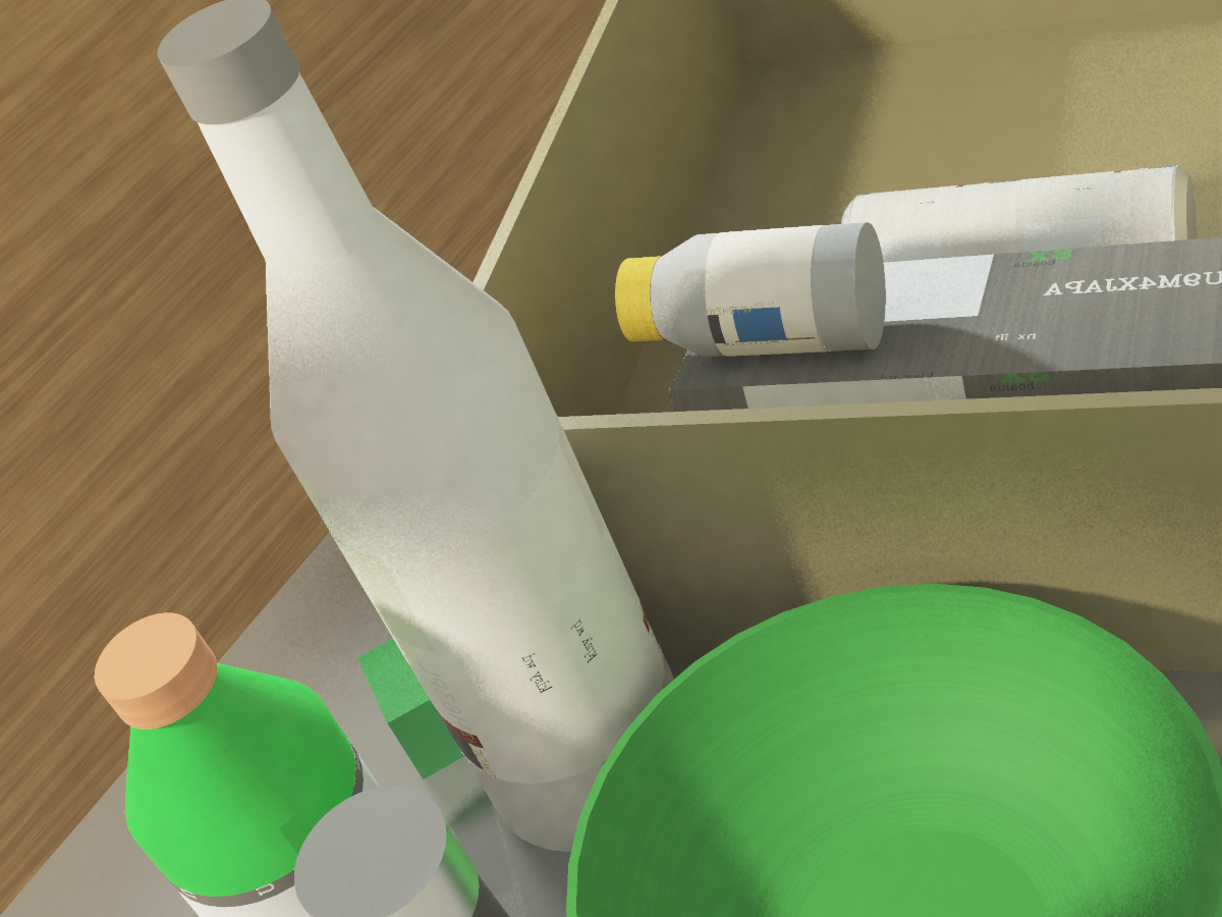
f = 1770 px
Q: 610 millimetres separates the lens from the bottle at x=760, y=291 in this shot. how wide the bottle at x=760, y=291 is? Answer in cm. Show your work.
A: Depth = 61.0 cm (given)
Edge pixels: (746, 230), (754, 353)
Size in the image = sqrt((754 - 746)**2 + (353 - 230)**2) = 123 px
Actual size = depth * size in the image / focal length = 61.0 * 123 / 1770 = 4.2 cm
